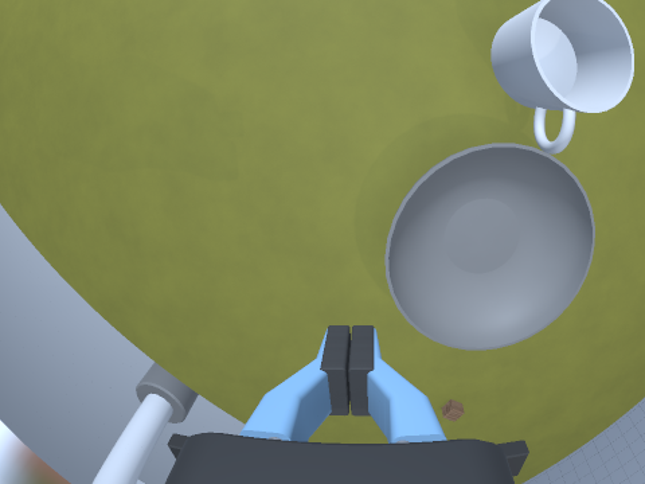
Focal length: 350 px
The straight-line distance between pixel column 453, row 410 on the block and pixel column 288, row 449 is 14.9 inches.
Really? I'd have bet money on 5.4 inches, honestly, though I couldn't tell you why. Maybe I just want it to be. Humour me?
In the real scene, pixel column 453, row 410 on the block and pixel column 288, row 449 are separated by 14.9 inches, point to point.
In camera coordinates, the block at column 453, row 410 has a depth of 14.9 inches.
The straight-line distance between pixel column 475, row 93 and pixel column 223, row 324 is 14.3 inches.
